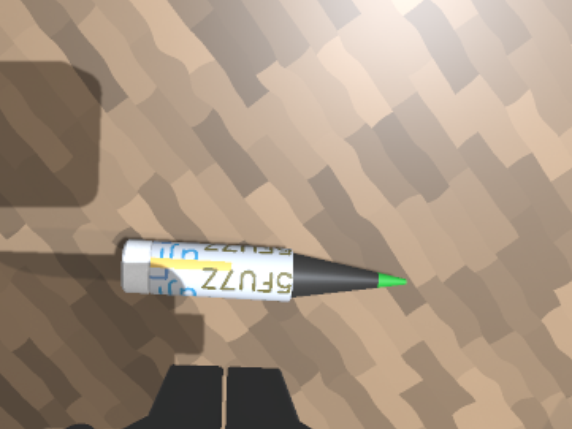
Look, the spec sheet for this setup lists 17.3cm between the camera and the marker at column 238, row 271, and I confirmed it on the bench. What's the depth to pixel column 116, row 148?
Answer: 17.6cm from the camera.
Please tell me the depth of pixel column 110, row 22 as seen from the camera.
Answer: The camera is 16.8cm from pixel column 110, row 22.
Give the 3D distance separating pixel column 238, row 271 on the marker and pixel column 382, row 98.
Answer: 6cm
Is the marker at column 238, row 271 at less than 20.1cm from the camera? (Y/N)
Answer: Y.
